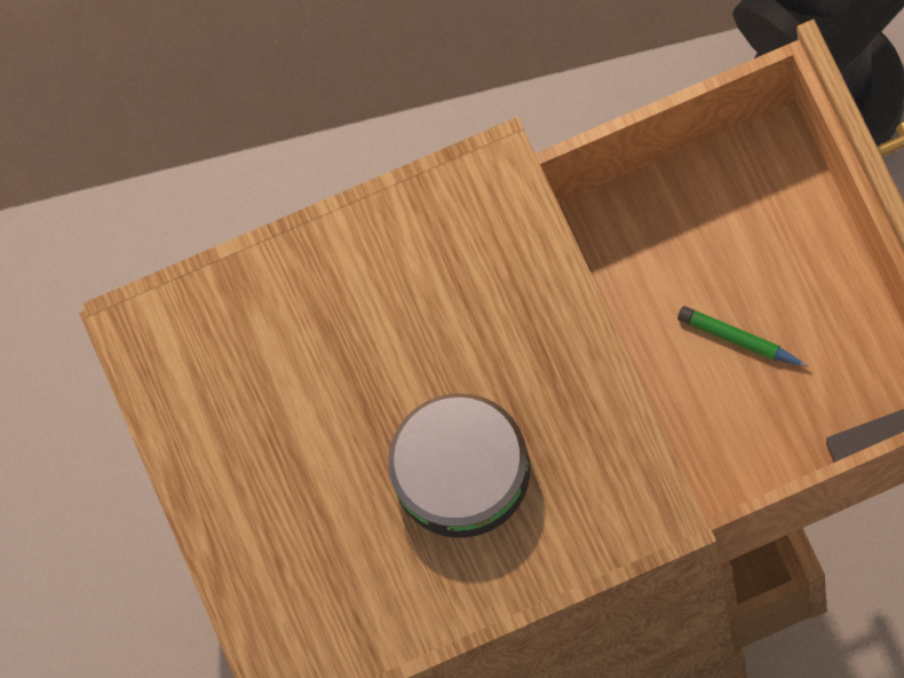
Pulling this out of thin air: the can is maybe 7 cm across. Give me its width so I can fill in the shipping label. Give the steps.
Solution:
Depth ≈ 257.3 cm
Edge pixels: (395, 491), (523, 439)
Apparent size = sqrt((523 - 395)^2 + (491 - 439)^2) = 138 px
Focal length ≈ 4210 px
Actual size = depth * apparent size / focal length = 257.3 * 138 / 4210 = 8.4 cm
